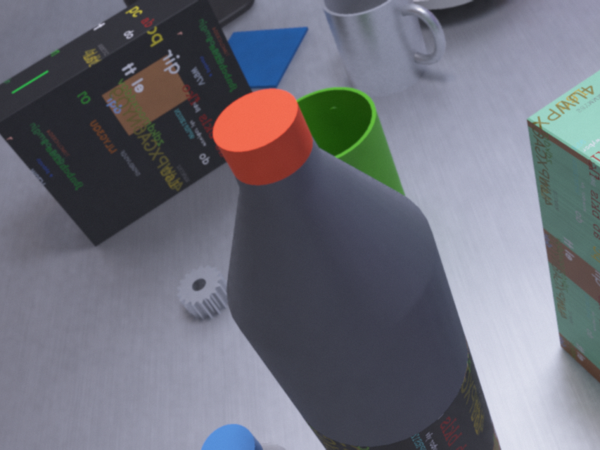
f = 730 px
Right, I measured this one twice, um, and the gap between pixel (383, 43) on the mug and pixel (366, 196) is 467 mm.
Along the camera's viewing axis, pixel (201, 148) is 746 mm out.
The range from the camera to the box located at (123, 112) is 683 mm.
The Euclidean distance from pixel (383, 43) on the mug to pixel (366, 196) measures 467 mm.
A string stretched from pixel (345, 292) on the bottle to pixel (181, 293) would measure 386 mm.
